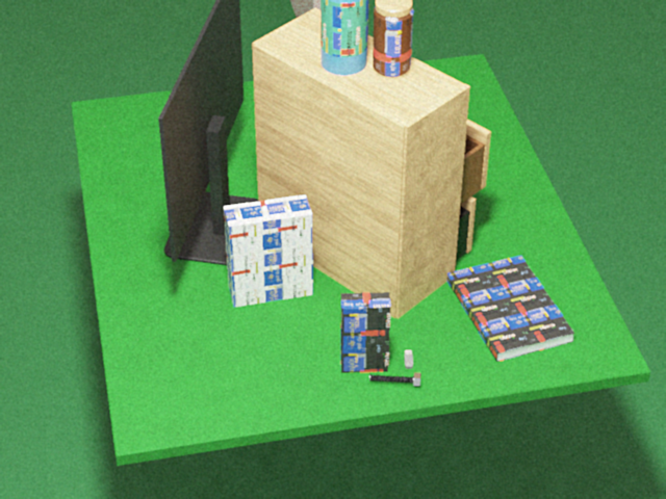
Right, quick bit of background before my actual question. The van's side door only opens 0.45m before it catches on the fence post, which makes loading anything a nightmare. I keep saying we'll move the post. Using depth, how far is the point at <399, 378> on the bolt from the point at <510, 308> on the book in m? roughly 0.29m
